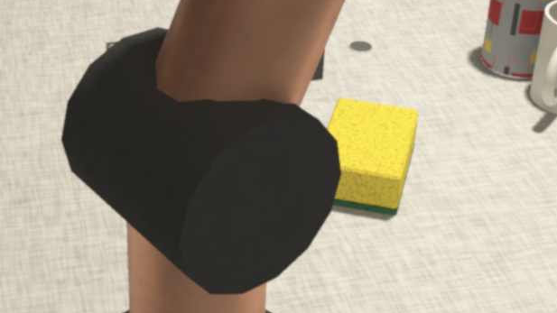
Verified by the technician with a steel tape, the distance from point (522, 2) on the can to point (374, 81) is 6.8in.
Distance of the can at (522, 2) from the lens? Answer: 46.1in.
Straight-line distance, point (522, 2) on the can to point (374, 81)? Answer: From what you told me, 6.8in.
